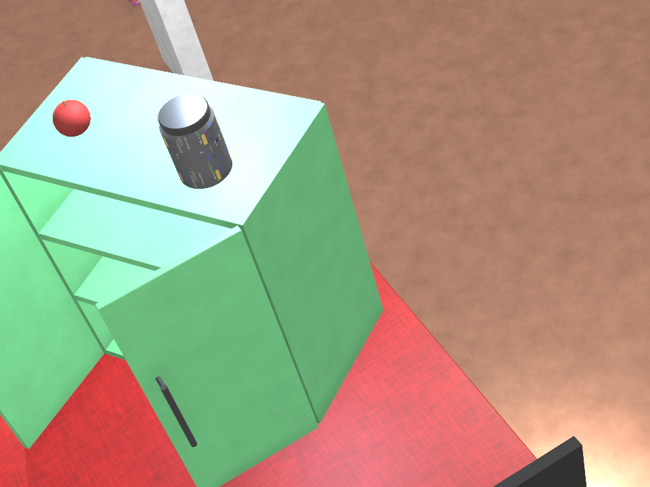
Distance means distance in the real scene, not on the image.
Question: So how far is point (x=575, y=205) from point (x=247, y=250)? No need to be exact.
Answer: about 5 feet

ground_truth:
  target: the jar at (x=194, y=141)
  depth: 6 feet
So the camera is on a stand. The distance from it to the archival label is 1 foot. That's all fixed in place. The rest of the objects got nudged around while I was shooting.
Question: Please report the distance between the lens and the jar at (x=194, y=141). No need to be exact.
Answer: 6 feet

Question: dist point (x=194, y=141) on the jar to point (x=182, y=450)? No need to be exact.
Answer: about 2 feet

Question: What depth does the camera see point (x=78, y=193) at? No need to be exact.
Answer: about 7 feet

